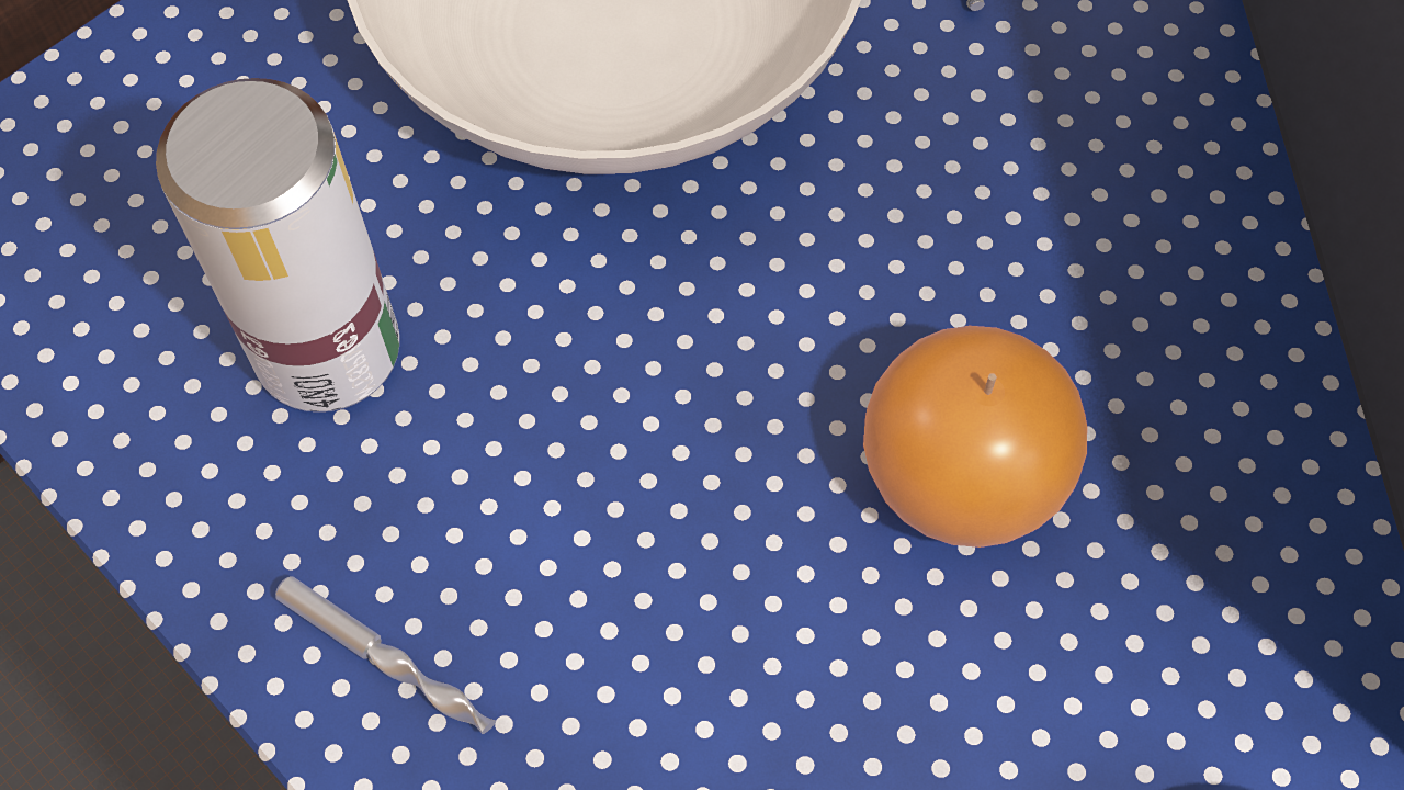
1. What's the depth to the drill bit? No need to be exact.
61cm.
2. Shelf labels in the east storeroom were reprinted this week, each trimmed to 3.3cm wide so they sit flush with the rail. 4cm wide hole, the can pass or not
No.
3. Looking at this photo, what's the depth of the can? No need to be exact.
55cm.
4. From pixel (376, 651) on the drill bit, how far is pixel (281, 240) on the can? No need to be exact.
14cm.
